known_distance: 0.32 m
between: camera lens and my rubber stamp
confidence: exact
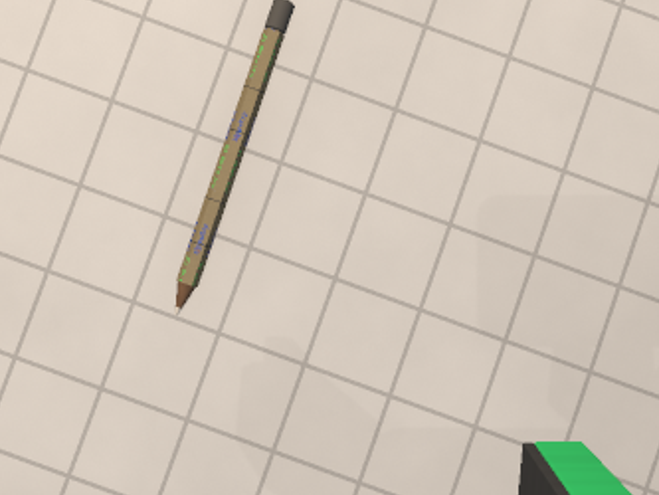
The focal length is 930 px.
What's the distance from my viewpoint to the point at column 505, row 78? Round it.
0.41 m.
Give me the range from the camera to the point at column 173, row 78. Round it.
0.4 m.
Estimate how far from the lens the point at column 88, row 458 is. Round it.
0.4 m.
